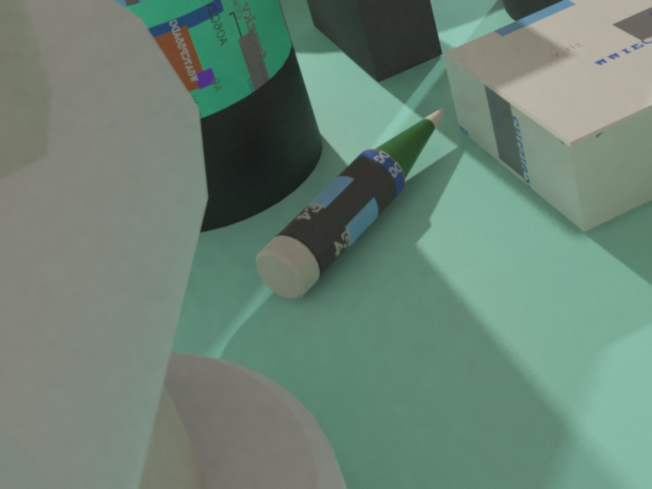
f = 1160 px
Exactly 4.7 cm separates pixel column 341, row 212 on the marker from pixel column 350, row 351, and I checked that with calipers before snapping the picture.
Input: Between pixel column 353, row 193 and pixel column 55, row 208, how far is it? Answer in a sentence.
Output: From pixel column 55, row 208 to pixel column 353, row 193 it is 18.2 cm.
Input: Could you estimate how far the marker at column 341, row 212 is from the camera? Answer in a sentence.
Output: The distance from the camera to the marker at column 341, row 212 is 33.7 cm.
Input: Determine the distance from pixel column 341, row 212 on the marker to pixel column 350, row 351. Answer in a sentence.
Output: The Euclidean distance from pixel column 341, row 212 on the marker to pixel column 350, row 351 measures 4.7 cm.
